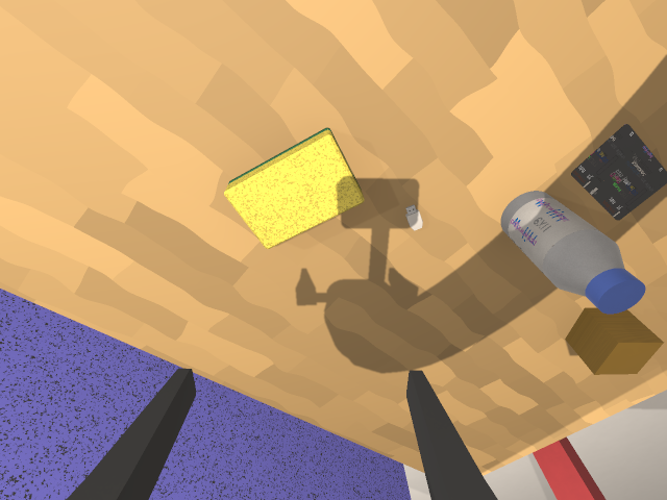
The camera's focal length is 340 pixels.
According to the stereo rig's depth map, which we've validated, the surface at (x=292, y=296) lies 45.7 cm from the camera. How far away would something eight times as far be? 365.6 cm
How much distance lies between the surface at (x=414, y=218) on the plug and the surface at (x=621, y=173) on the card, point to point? 23.8 cm
